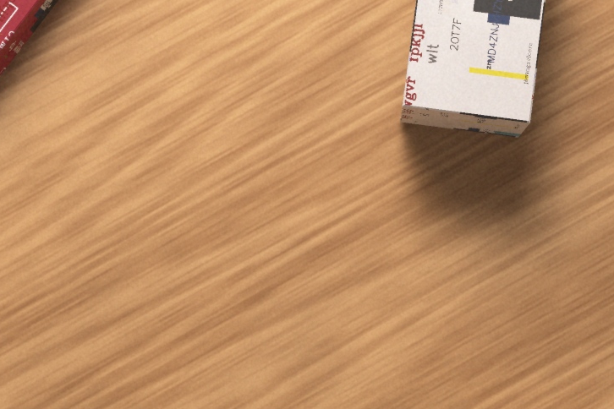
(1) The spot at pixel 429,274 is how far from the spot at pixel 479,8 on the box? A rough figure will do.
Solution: The distance from the spot at pixel 479,8 on the box to the spot at pixel 429,274 is 6 inches.
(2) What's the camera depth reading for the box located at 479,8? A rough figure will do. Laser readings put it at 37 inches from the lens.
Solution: Along the camera's viewing axis, the box located at 479,8 is 37 inches out.
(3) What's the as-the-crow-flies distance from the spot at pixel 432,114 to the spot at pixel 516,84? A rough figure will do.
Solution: Measured point to point, the spot at pixel 432,114 and the spot at pixel 516,84 are 2 inches apart.
